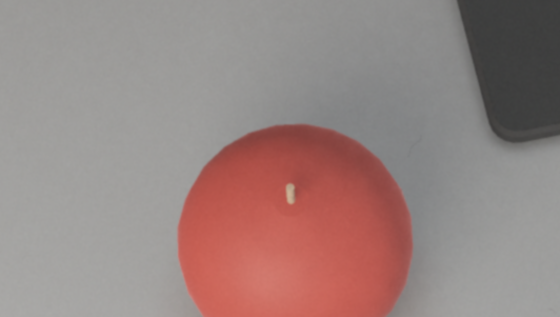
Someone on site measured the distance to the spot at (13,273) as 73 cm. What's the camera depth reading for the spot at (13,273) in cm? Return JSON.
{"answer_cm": 73}
